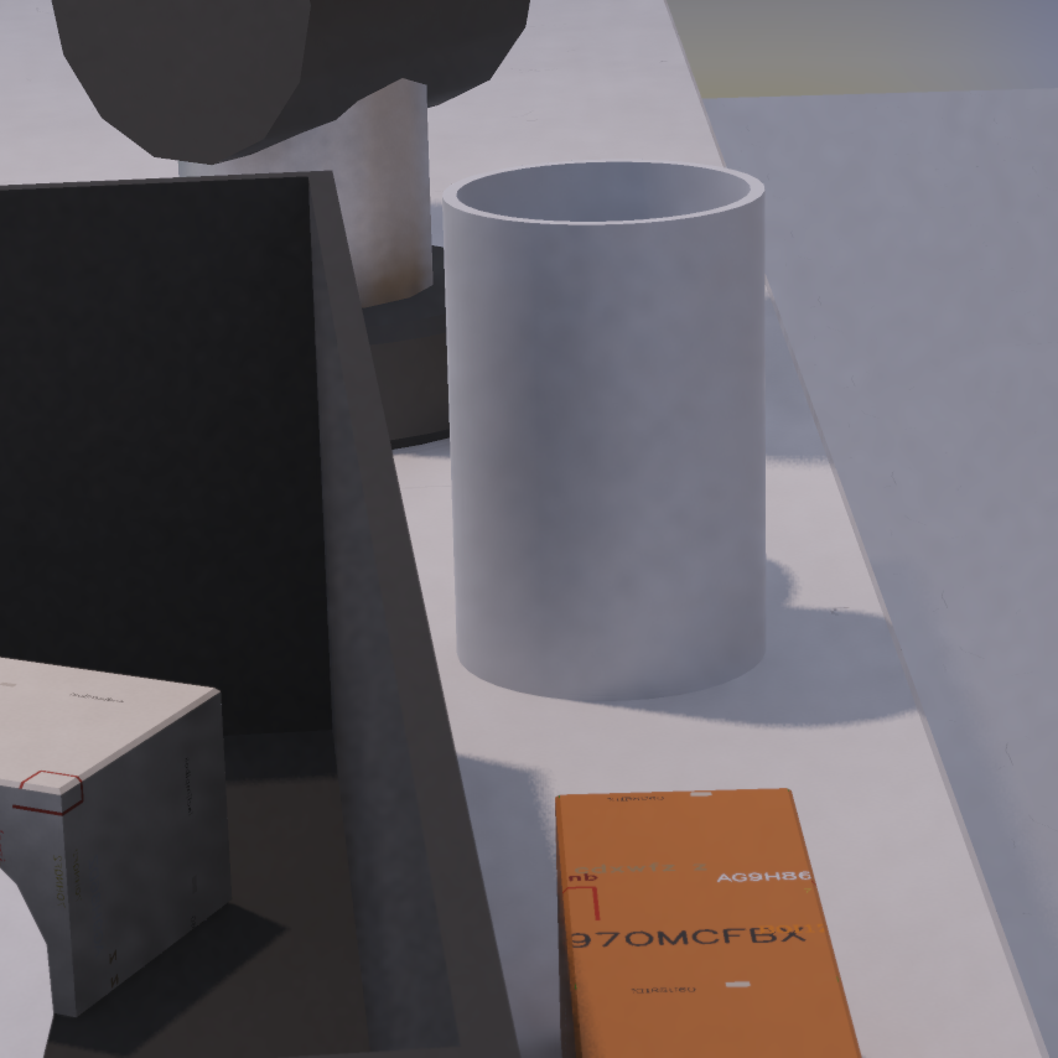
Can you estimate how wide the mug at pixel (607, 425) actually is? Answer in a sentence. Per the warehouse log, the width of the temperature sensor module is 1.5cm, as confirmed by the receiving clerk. The true width of the mug at pixel (607, 425) is 6.8cm.
